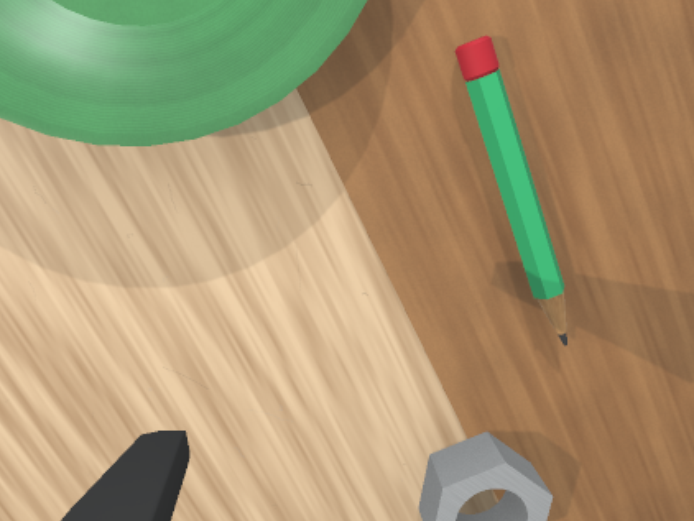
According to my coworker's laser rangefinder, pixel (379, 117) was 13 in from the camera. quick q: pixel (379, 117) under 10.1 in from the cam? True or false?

false

